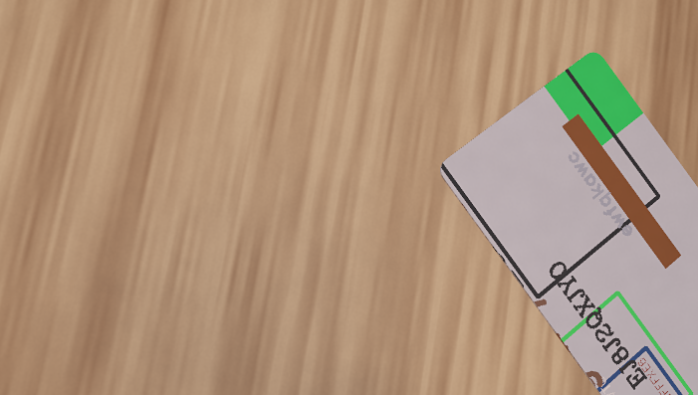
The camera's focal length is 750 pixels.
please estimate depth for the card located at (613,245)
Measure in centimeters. approx. 18.7 cm
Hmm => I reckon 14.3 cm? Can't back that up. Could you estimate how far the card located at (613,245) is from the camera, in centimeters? approx. 18.7 cm
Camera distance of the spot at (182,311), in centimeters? approx. 16.5 cm
